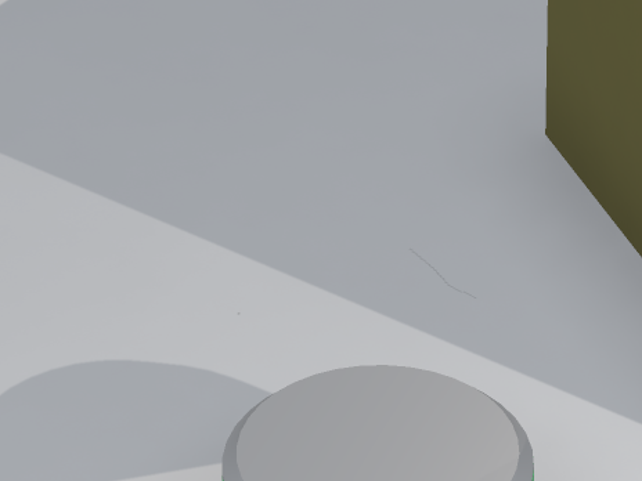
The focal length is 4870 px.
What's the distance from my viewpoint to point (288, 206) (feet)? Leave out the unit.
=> 4.9
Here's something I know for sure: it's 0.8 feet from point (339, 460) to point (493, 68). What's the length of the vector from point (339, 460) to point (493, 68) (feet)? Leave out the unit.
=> 0.8
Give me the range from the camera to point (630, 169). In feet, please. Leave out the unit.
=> 4.6
